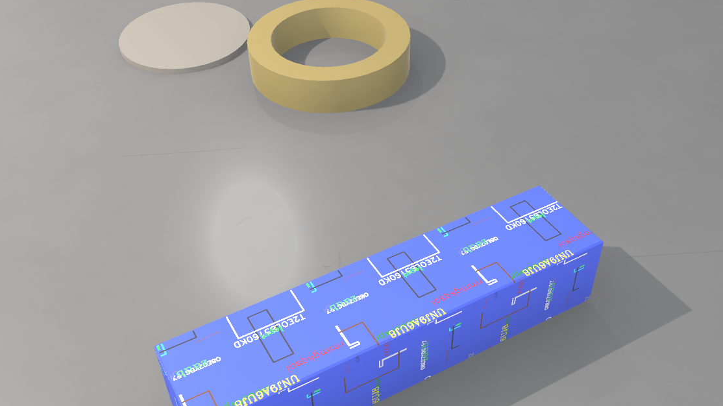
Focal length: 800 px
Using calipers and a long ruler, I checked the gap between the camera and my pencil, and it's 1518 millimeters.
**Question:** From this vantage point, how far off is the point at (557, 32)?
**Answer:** 568 millimeters

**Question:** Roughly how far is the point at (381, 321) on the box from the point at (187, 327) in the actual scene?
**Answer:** 104 millimeters

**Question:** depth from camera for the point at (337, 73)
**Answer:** 492 millimeters

